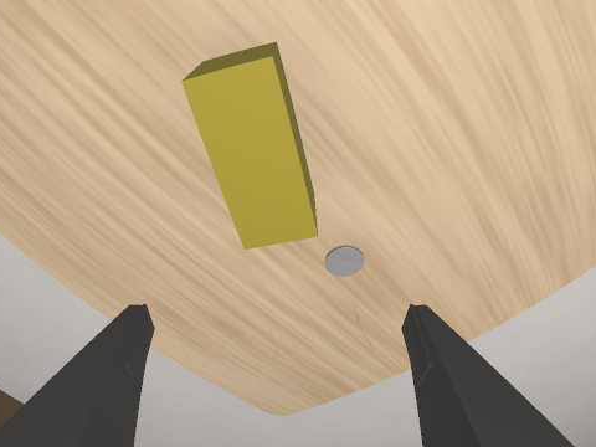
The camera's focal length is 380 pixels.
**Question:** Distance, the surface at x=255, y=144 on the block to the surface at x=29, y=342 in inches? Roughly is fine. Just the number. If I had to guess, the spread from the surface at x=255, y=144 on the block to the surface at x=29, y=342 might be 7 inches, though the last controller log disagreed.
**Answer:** 10

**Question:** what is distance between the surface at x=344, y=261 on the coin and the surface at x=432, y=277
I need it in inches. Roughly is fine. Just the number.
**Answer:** 2

